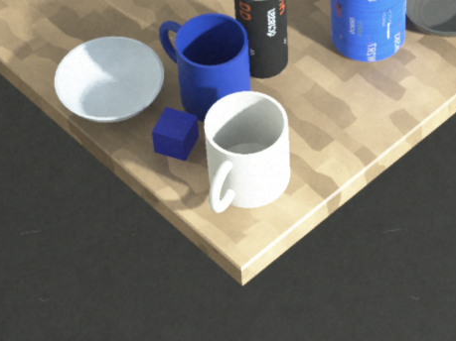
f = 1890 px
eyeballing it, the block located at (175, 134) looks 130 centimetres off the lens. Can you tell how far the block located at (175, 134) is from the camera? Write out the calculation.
True span ≈ 4.4 cm
Edge pixels: (154, 127), (196, 140)
Span in pixels = √((196 − 154)² + (140 − 127)²) = 44 px
Distance = focal length × true span ÷ span in pixels = 1890 × 4.4 ÷ 44 = 189.0 cm
